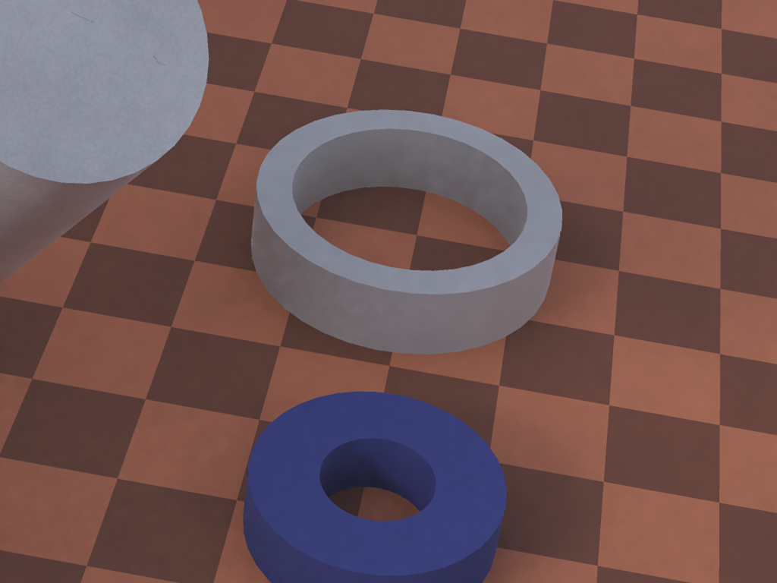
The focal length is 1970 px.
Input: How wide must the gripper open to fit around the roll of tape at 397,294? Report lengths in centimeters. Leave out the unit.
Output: 9.6
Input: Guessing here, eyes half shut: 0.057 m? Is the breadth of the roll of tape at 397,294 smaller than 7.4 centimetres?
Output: No
